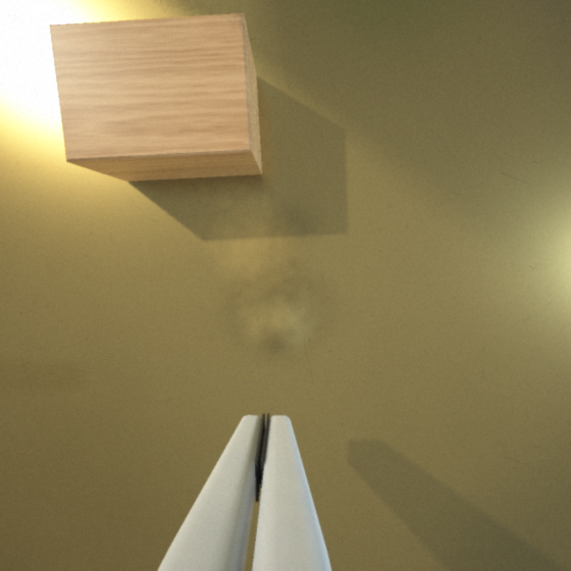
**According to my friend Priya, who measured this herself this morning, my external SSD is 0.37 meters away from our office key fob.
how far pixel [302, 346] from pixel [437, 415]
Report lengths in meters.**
0.083

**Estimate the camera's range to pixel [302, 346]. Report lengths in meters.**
0.195

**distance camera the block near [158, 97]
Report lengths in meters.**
0.13

